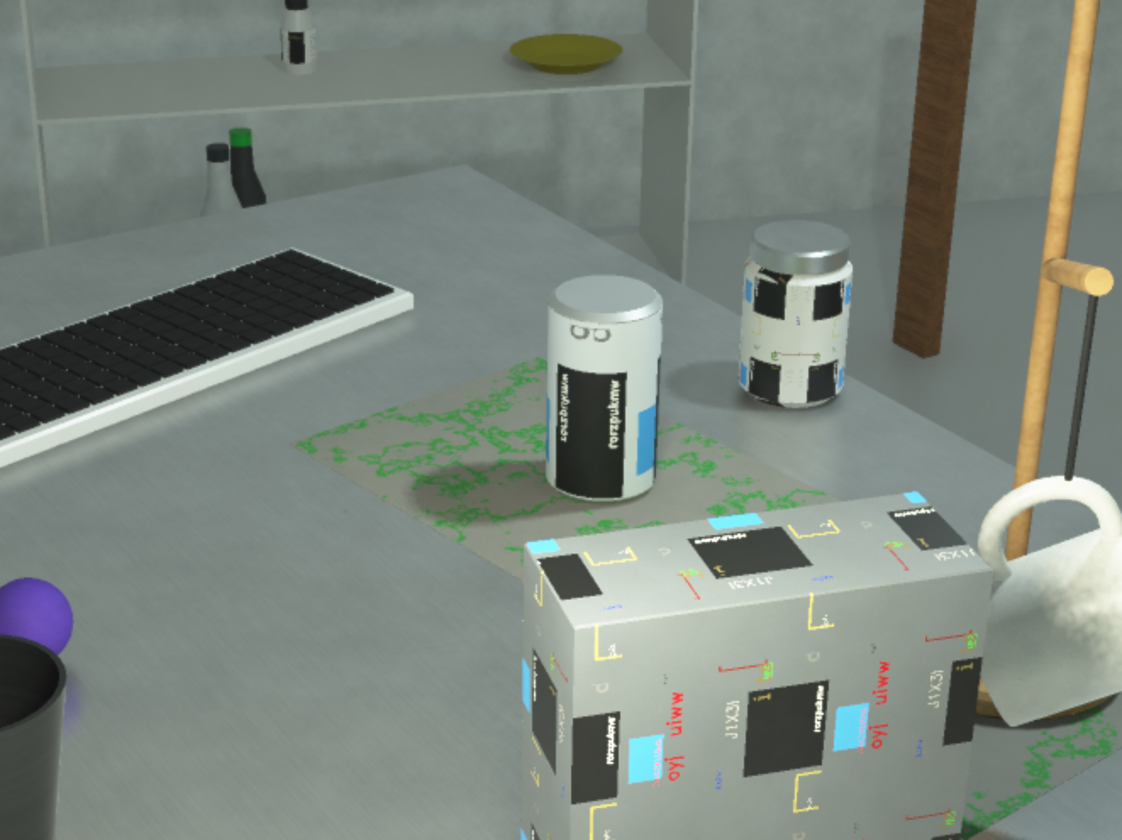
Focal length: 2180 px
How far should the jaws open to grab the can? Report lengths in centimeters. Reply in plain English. That'd be about 6.4 cm.
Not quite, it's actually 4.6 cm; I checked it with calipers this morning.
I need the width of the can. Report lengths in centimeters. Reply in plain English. 4.6 cm
